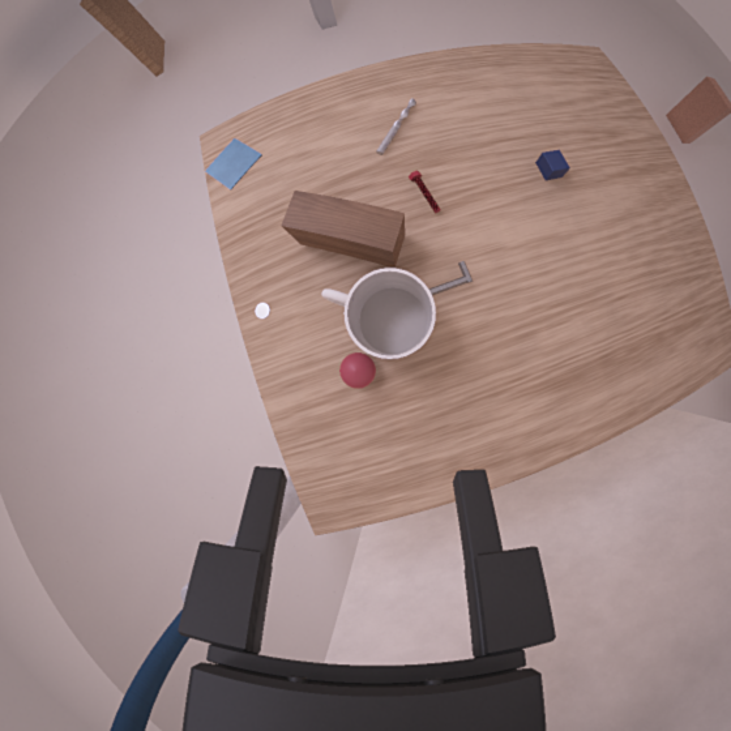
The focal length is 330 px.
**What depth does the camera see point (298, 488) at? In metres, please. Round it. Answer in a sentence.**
In camera coordinates, point (298, 488) has a depth of 0.43 metres.

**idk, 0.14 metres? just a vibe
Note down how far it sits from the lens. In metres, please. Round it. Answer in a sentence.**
Seen from the camera, point (298, 488) lies at a depth of 0.43 metres.

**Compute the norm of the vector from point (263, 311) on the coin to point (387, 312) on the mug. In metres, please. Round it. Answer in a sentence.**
In the real scene, point (263, 311) on the coin and point (387, 312) on the mug are separated by 0.16 metres, point to point.

